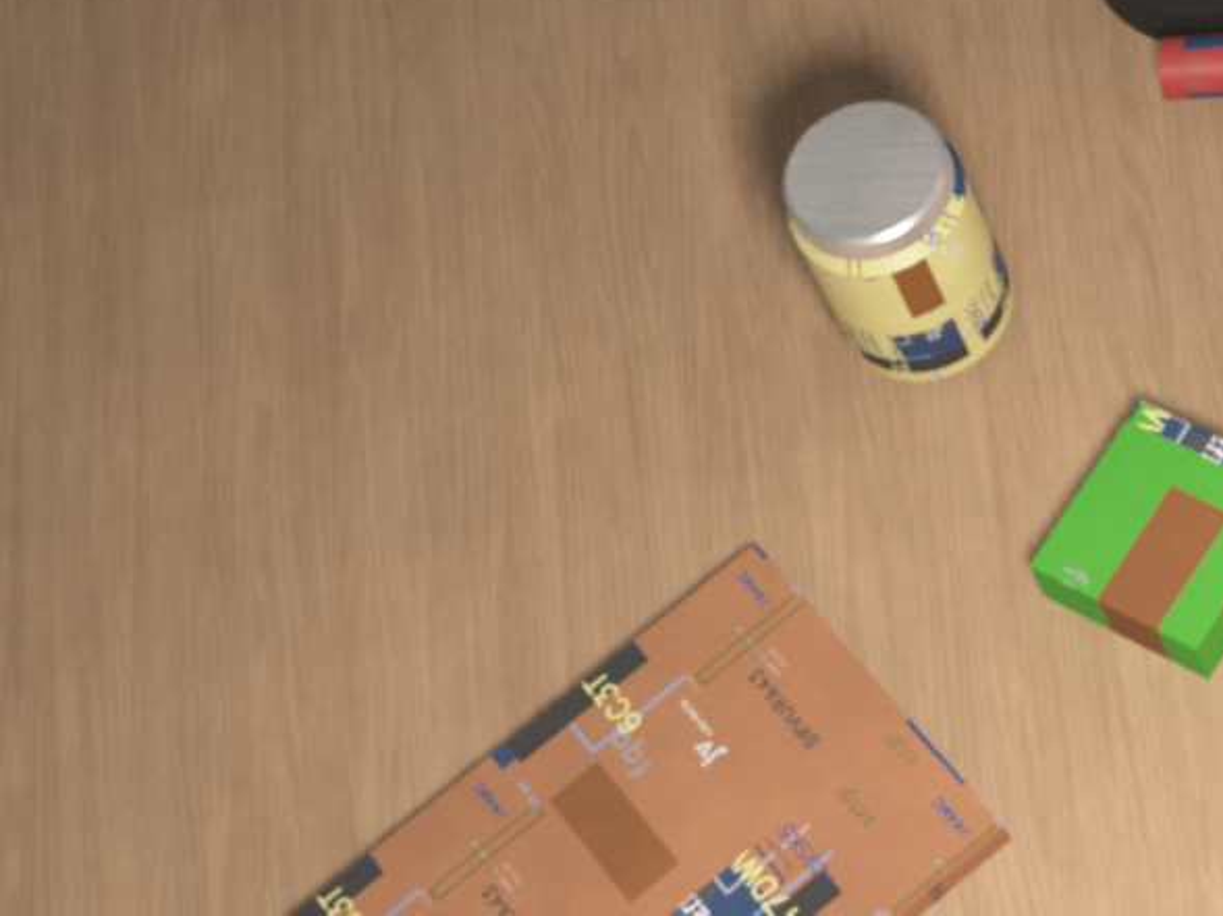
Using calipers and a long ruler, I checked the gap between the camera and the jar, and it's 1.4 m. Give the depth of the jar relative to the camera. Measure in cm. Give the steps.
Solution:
Depth = 140.0 cm (given)
There's nothing to calculate: the depth is 140.0 cm.
